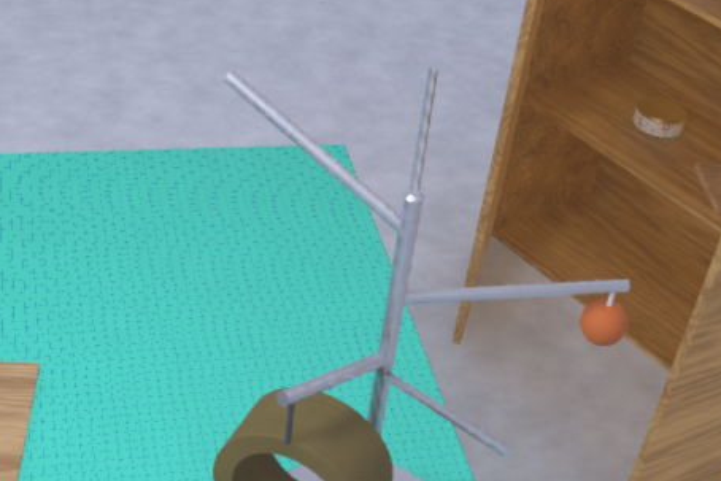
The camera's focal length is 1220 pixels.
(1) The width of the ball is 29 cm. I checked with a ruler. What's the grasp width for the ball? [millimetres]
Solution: Roughly 29 mm. The 29 cm figure must have the wrong number or unit.
